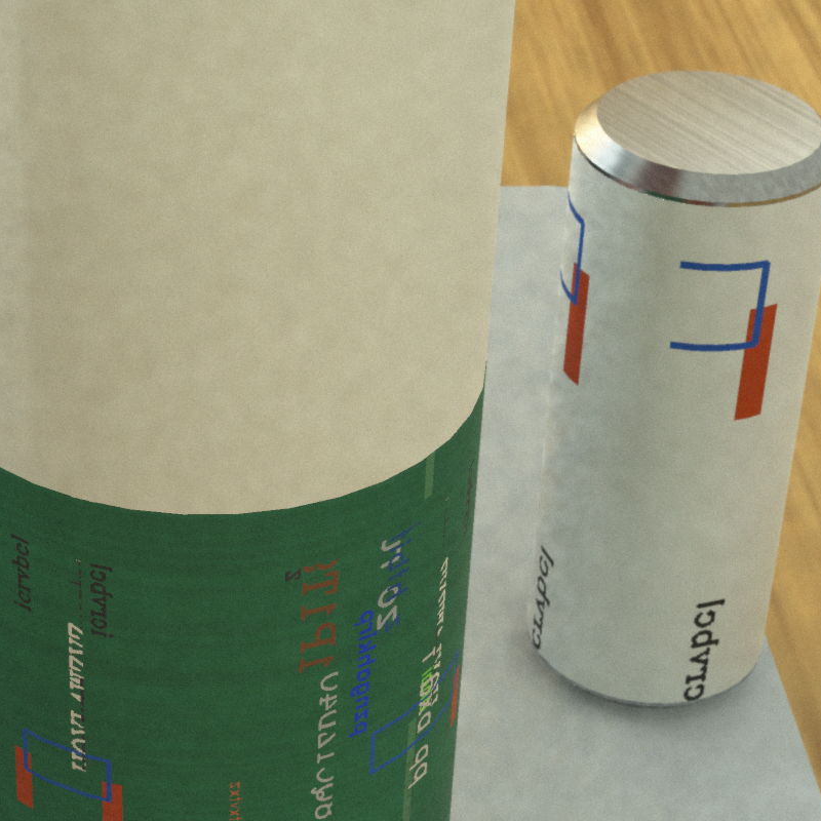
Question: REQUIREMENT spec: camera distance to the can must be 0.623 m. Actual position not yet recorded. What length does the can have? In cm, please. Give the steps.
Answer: Depth ~ 54.8 cm
Edge pixels: (618, 703), (719, 73)
Apparent size = sqrt((719 - 618)**2 + (703 - 73)**2) = 638 px
Focal length ~ 2580 px
Physical size = depth * apparent size / focal length = 54.8 * 638 / 2580 = 13.6 cm
